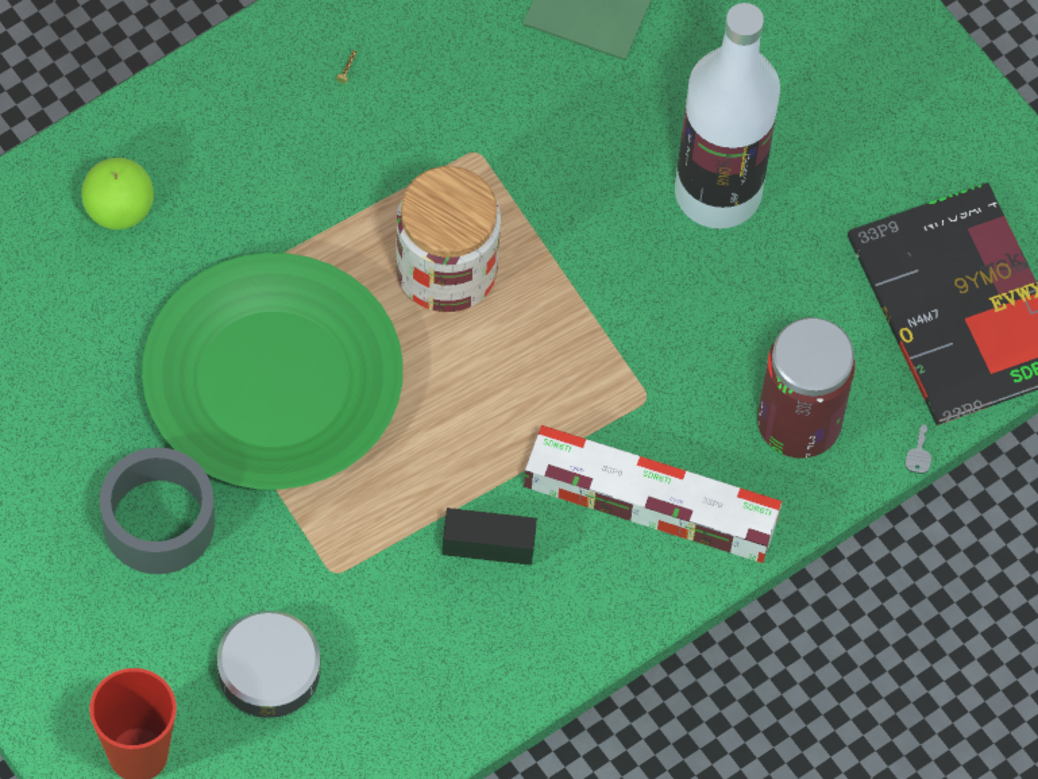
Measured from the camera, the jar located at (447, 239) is 3.9m away.
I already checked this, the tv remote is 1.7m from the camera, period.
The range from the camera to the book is 4m.
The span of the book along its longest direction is 0.2m.
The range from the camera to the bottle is 3.9m.
